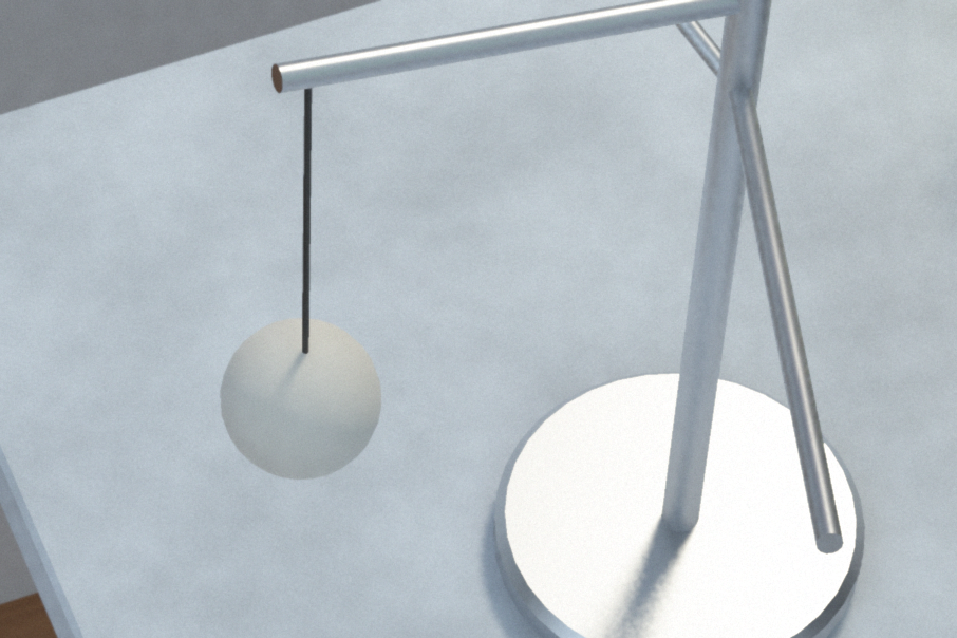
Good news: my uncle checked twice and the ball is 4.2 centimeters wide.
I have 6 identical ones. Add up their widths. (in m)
0.252 m.
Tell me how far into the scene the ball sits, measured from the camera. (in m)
Approx. 1.168 m.
